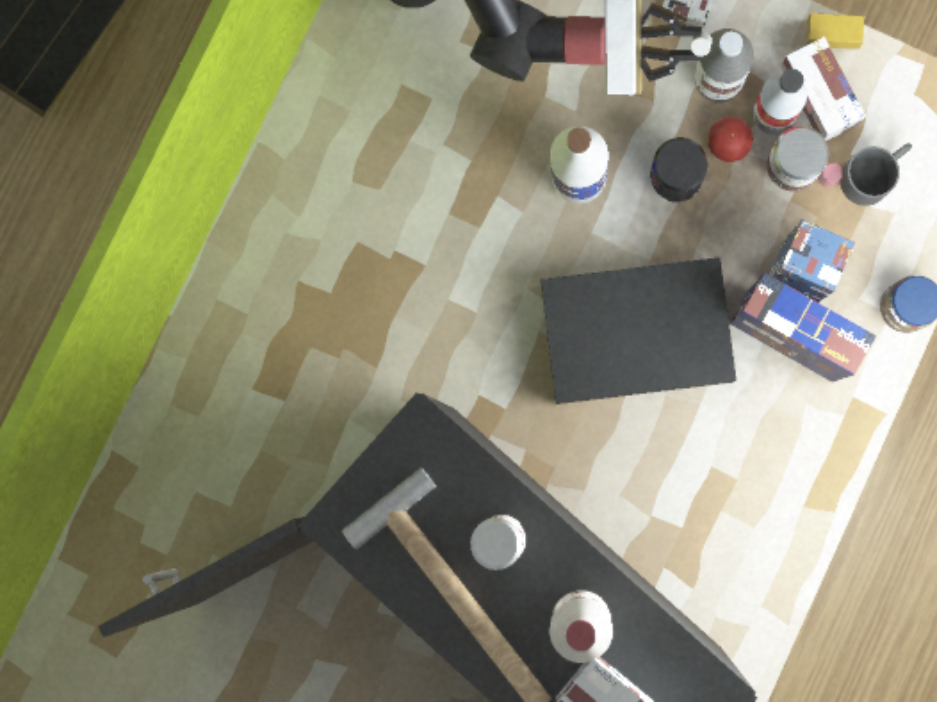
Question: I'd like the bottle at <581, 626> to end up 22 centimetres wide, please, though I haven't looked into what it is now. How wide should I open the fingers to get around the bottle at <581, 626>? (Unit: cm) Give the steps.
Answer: Depth ≈ 189.9 cm
Edge pixels: (551, 626), (611, 626)
Size in the image = 611 − 551 = 60 px
Focal length ≈ 1870 px
Real size = depth × size in the image / focal length = 189.9 × 60 / 1870 = 6.1 cm
